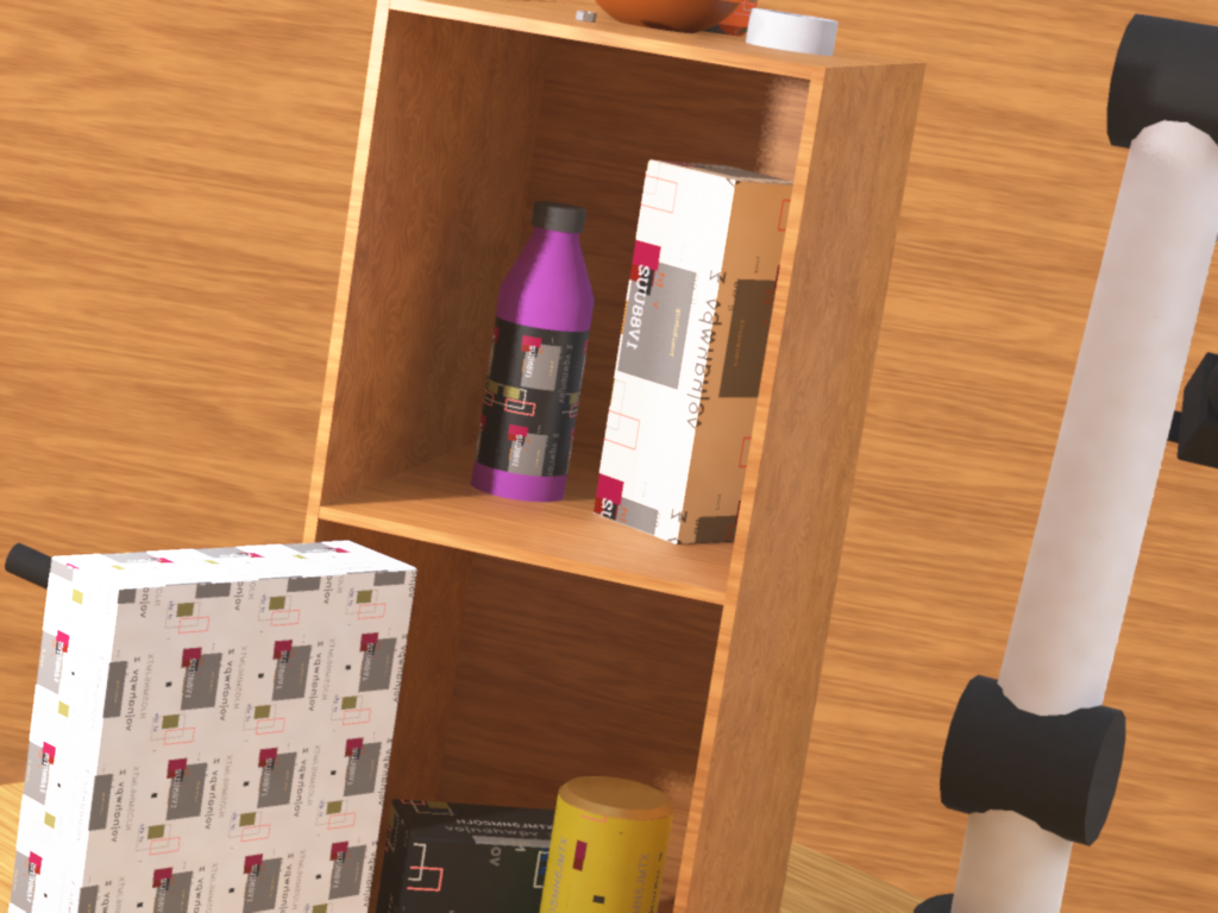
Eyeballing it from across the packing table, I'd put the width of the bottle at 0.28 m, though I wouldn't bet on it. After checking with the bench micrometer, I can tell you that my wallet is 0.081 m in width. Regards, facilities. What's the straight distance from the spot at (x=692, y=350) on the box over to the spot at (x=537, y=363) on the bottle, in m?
Looks like 0.1 m.
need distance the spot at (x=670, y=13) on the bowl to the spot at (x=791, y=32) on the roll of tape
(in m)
Just about 0.07 m.
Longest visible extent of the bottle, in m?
It's 0.17 m long.
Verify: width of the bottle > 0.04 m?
yes
